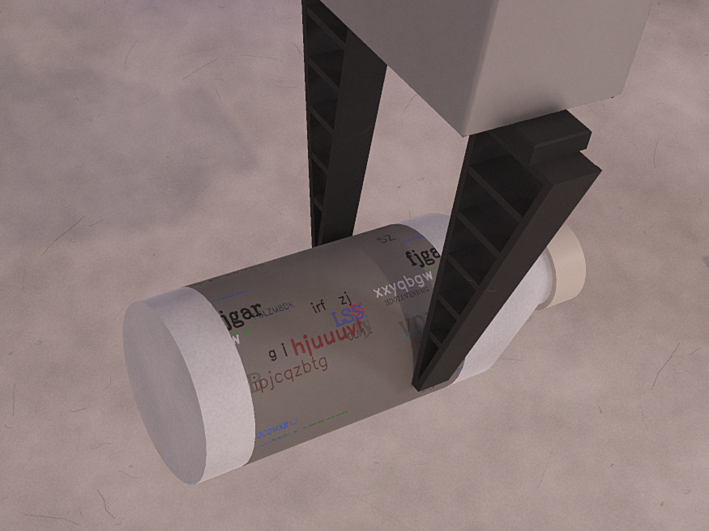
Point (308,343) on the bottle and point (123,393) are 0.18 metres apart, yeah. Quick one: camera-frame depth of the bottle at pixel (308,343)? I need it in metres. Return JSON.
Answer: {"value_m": 0.285}
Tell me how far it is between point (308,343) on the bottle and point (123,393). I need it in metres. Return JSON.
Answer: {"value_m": 0.18}
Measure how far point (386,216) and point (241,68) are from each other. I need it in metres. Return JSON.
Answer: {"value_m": 0.111}
